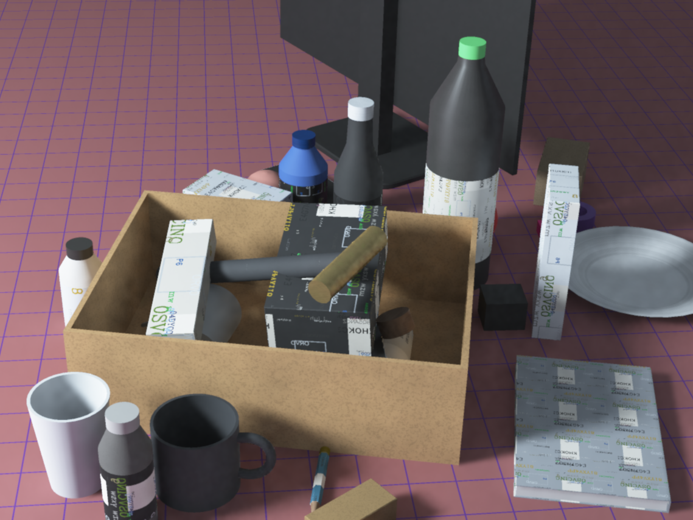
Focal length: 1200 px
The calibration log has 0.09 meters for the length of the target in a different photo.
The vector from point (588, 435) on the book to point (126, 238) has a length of 0.55 meters.
